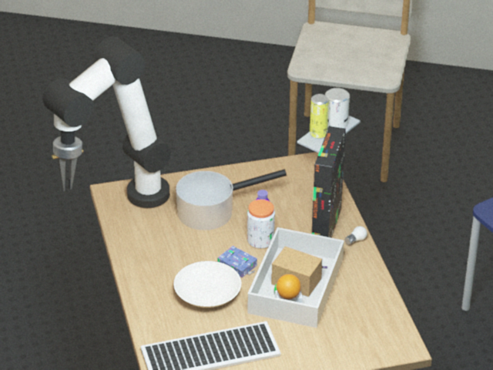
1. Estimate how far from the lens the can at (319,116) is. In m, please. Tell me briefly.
Estimated at 4.57 m.
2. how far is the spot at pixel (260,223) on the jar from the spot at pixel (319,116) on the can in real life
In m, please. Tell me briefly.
It comes to 0.4 m.
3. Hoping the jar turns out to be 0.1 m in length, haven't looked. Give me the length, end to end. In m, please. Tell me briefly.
It's 0.14 m long.
